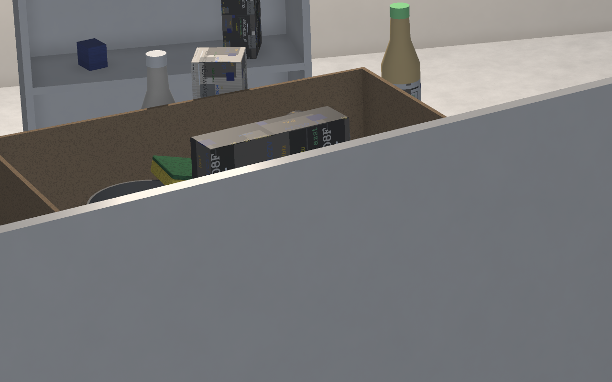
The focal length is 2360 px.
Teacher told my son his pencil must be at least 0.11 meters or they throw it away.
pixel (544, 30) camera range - 6.57 meters
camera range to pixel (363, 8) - 6.44 meters
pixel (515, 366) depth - 3.04 meters
